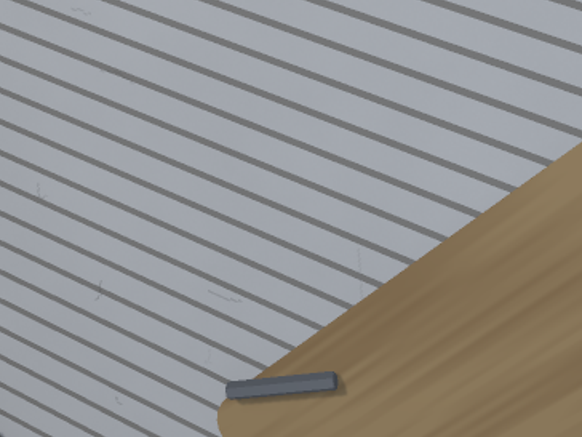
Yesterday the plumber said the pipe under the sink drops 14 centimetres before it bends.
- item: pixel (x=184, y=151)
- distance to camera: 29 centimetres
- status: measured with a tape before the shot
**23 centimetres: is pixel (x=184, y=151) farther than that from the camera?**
yes

